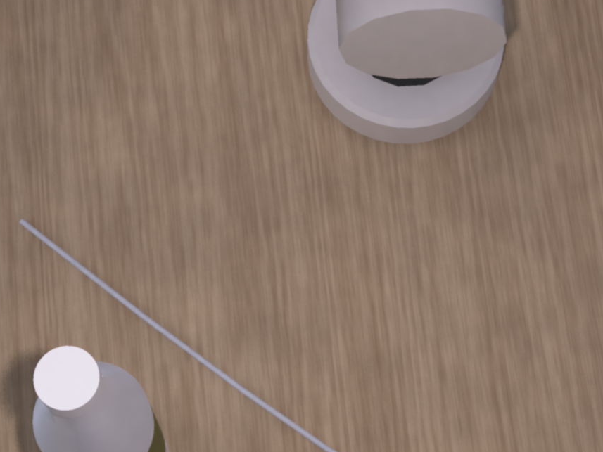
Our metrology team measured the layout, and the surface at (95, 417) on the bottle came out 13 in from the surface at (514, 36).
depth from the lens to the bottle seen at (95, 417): 23.7 in
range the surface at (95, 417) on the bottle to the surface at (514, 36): 13 in
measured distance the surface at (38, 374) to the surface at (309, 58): 10.6 in
